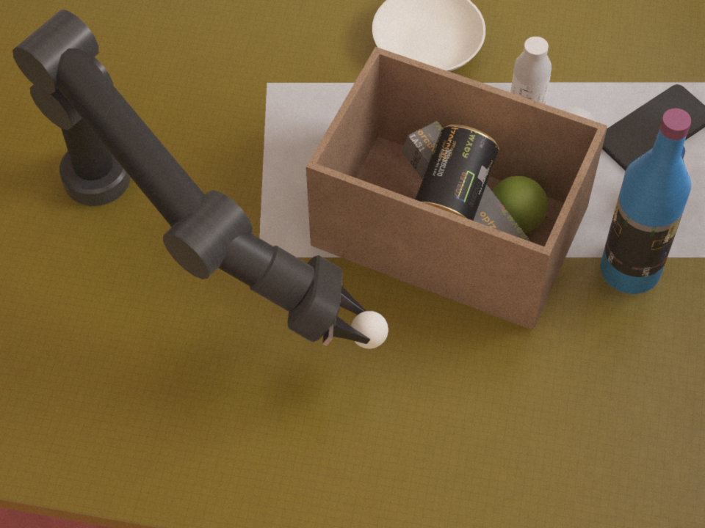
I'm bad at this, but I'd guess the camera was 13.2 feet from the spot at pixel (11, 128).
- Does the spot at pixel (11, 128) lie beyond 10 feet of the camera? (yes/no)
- No.
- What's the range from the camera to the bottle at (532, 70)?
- Somewhere near 5.8 feet.
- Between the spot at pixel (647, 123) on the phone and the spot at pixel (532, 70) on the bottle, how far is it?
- My estimate is 0.6 feet.
